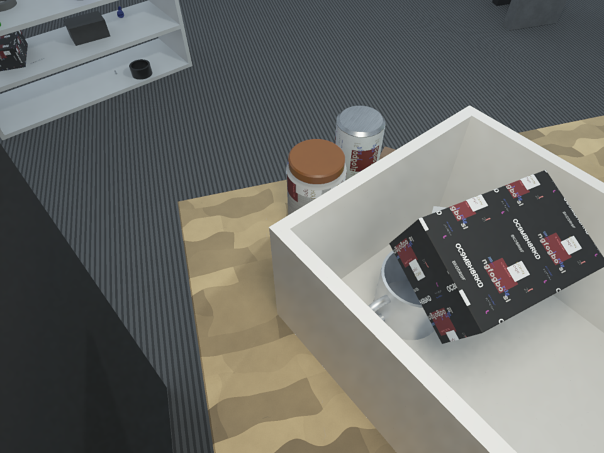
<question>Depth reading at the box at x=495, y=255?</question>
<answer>It's roughly 39.1 cm from the lens.</answer>
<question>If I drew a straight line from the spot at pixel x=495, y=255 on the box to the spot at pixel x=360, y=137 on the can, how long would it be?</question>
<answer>25.6 cm or so.</answer>
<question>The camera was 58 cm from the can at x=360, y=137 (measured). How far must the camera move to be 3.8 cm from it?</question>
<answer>That comes to 54.2 cm.</answer>
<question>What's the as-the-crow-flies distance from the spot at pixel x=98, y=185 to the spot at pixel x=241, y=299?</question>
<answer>It comes to 130.6 cm.</answer>
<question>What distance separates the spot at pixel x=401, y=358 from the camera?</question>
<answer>That's 33.7 cm.</answer>
